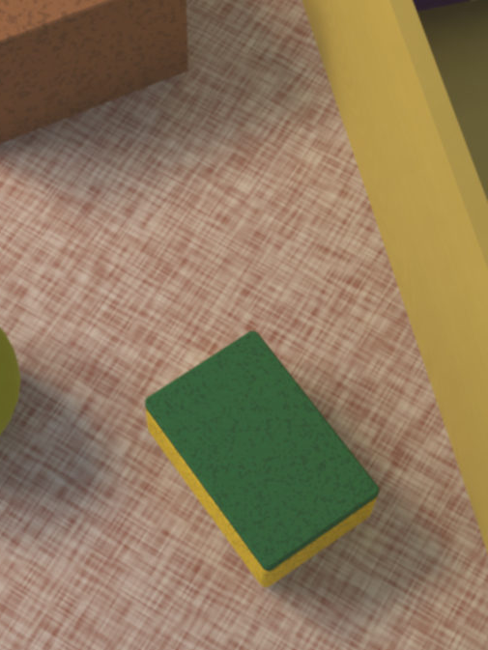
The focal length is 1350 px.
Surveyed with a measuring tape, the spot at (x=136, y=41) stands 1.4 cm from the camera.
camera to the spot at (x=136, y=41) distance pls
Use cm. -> It looks closer to 61 cm, so I'd double-check that 1.4 cm.
